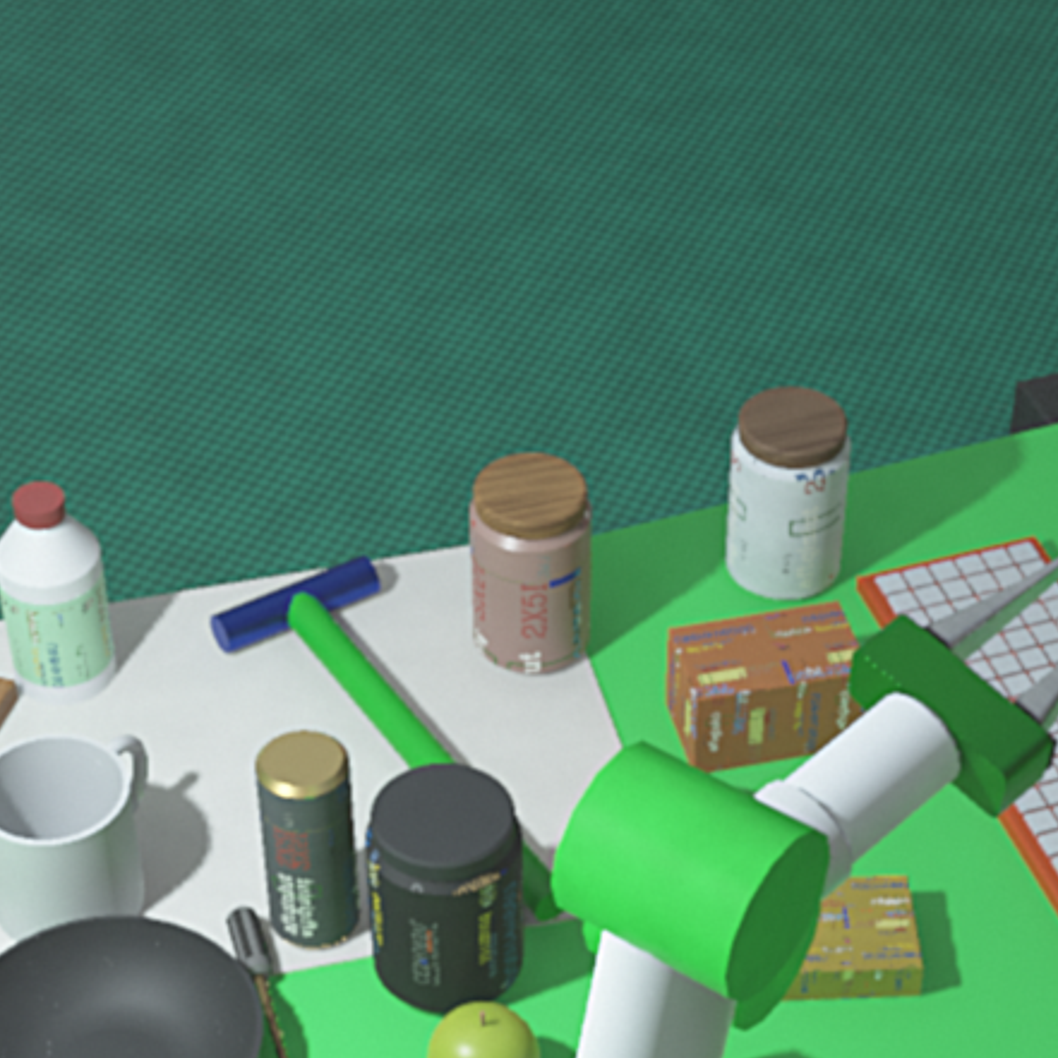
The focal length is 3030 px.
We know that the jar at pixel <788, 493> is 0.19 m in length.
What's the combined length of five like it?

0.95 m

